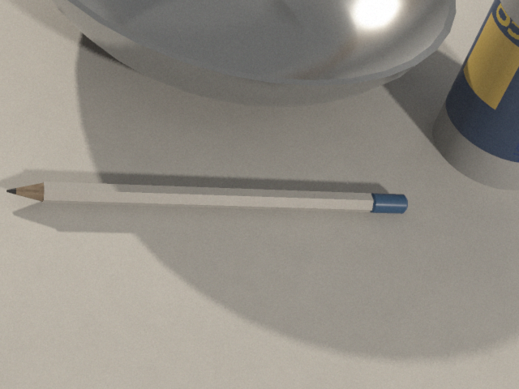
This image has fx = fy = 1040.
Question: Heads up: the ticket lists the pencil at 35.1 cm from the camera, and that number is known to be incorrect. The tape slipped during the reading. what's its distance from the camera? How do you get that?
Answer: True size ≈ 14.4 cm
Edges: (6, 191), (407, 203)
Size in the image = √((407 − 6)² + (203 − 191)²) = 401 px
Depth = focal length × true size / size in the image = 1040 × 14.4 / 401 = 37.3 cm
